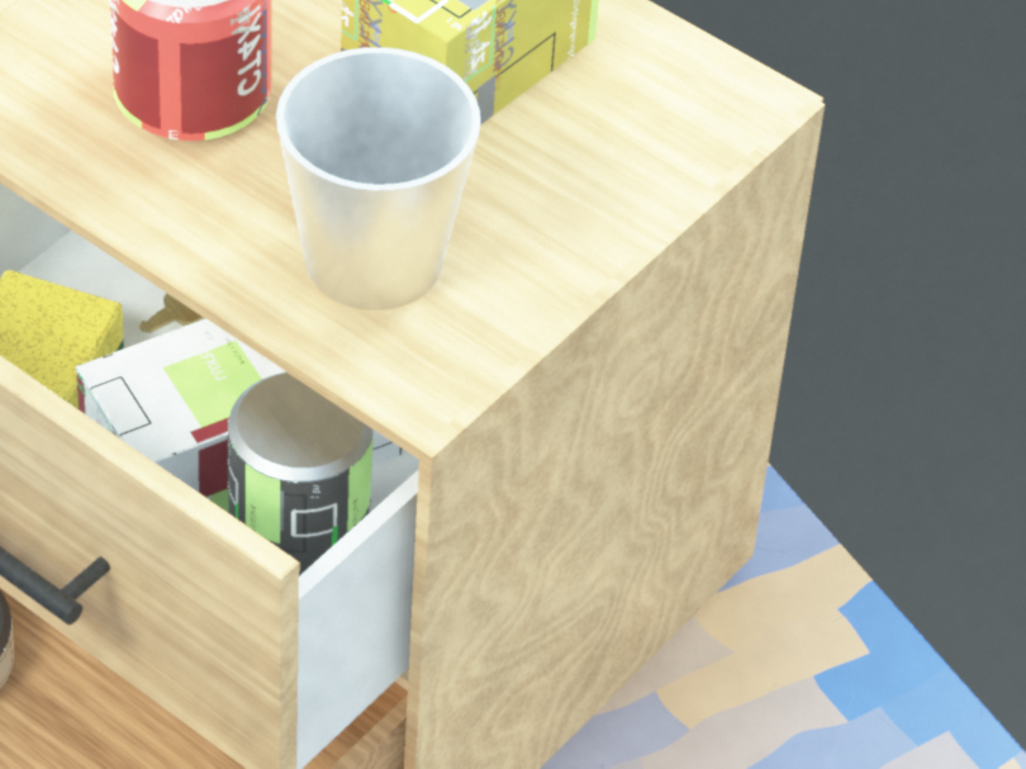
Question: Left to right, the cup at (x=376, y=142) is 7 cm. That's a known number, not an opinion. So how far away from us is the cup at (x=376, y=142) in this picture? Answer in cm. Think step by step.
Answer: Actual size = 7.0 cm, as given
Edges: (282, 152), (459, 201)
Size in the image = sqrt((459 - 282)^2 + (201 - 152)^2) = 184 px
Focal length ≈ 3530 px
Depth = focal length * actual size / size in the image = 3530 * 7.0 / 184 = 134.3 cm
